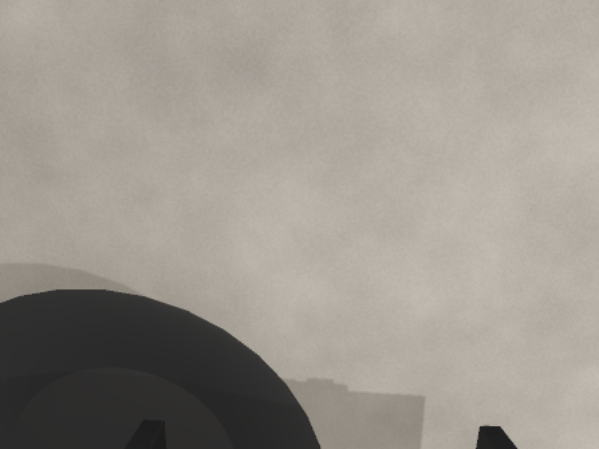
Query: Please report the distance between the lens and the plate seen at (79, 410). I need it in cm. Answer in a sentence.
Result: In camera coordinates, the plate seen at (79, 410) has a depth of 15.5 cm.
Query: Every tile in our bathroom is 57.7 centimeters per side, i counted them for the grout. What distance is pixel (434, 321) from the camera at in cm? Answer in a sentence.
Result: The z-distance from the camera to pixel (434, 321) is 14.7 cm.
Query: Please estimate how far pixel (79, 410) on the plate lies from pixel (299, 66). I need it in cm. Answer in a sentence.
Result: The Euclidean distance from pixel (79, 410) on the plate to pixel (299, 66) measures 14.3 cm.
